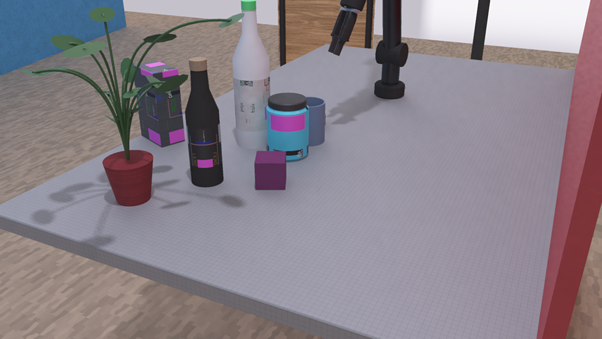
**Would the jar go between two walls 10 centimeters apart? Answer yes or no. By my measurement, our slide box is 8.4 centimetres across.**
yes

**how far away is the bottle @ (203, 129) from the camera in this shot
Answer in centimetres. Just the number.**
95.9

